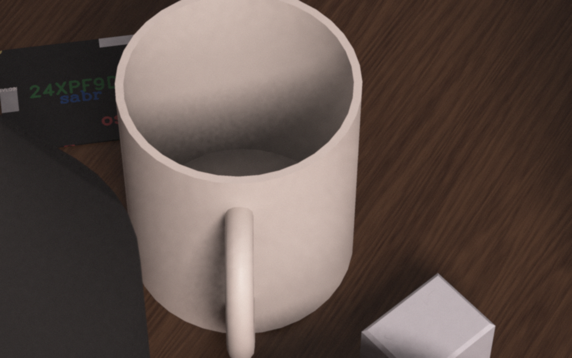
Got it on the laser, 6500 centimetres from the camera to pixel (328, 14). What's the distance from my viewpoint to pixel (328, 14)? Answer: Roughly 85.2 centimetres. The 6500 centimetres figure must have the wrong number or unit.
